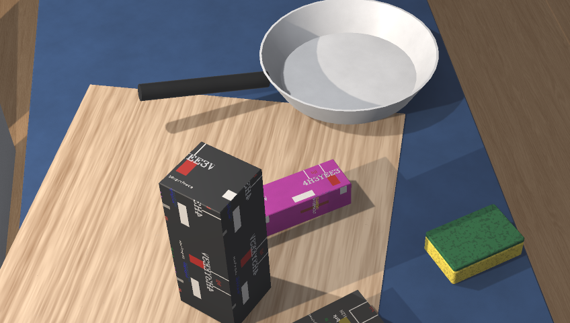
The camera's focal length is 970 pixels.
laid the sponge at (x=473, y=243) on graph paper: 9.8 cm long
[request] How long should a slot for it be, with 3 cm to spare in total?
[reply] 12.8 cm
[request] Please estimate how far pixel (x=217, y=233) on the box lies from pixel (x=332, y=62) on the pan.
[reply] 47.9 cm
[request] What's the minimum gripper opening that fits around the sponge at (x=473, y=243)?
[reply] 6.5 cm
